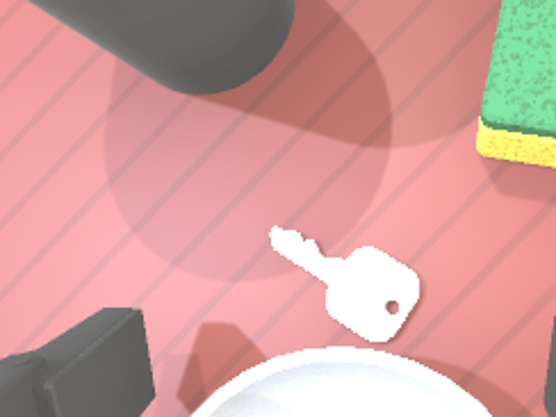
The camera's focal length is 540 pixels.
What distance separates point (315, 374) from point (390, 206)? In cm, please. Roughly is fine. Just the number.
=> 5
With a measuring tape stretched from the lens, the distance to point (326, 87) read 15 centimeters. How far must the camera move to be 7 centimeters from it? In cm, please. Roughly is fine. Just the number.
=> 8
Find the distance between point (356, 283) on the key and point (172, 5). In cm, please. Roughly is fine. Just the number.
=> 7
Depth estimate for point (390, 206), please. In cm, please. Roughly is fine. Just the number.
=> 14
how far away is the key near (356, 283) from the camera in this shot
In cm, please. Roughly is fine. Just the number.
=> 13
